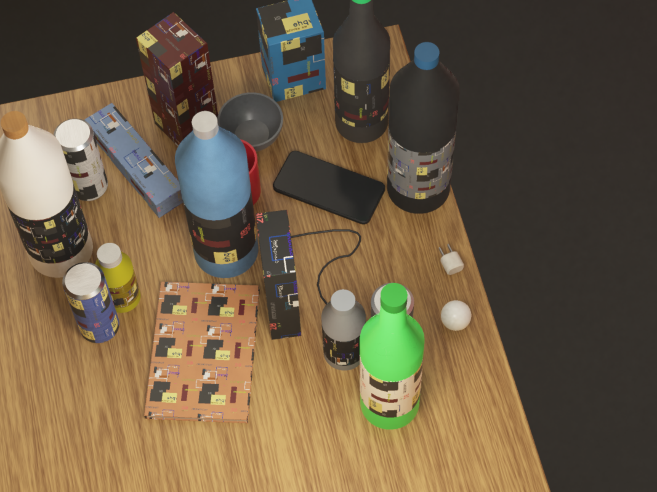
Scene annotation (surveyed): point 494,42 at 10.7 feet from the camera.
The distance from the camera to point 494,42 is 10.7 feet.
